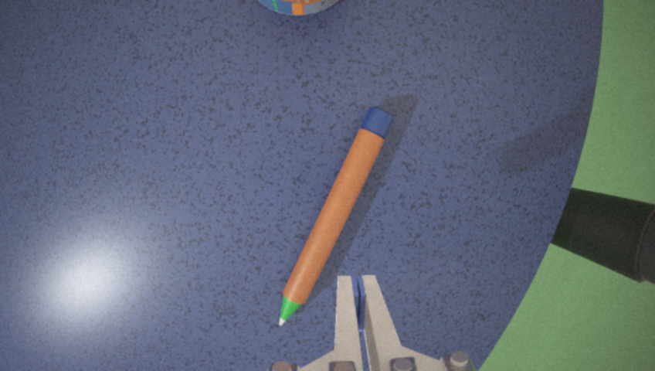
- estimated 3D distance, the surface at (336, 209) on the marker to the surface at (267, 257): 5.7 centimeters
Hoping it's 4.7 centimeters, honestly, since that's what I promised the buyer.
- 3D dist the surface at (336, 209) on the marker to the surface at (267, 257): 5.7 centimeters
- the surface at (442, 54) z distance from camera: 17.9 centimeters
